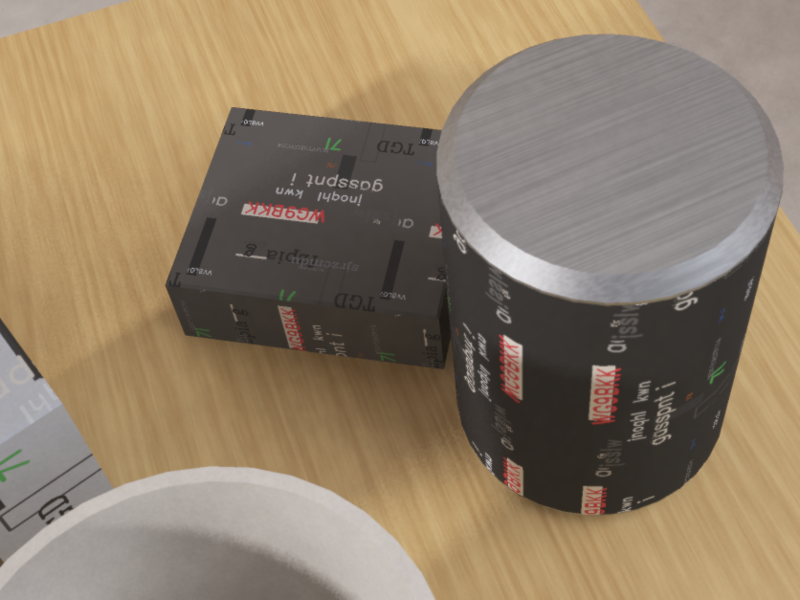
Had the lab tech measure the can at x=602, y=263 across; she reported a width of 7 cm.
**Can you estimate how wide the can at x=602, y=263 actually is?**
7 cm

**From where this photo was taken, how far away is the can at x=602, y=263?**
25.5 cm

